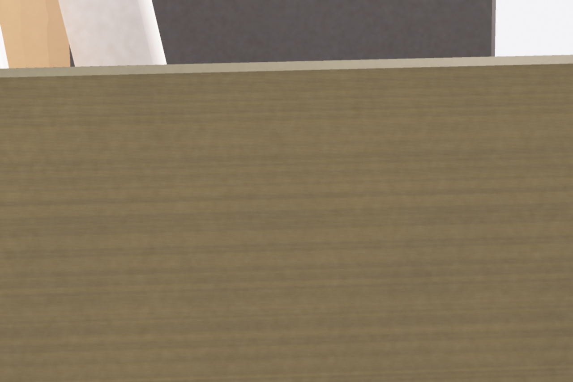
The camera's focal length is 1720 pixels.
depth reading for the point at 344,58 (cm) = 168.8
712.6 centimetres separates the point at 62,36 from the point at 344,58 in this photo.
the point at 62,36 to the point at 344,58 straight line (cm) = 712.6
